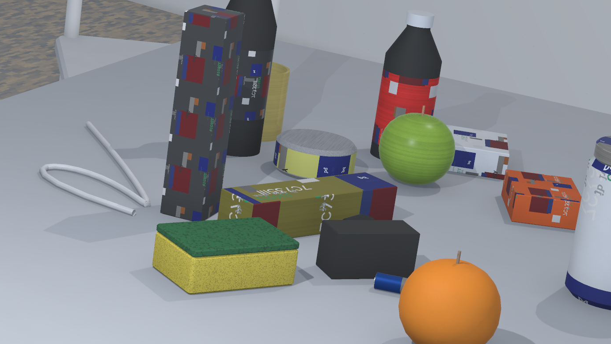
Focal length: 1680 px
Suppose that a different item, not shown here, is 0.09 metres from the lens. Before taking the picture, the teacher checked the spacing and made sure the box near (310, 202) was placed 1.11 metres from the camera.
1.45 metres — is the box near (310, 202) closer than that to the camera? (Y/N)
Y.

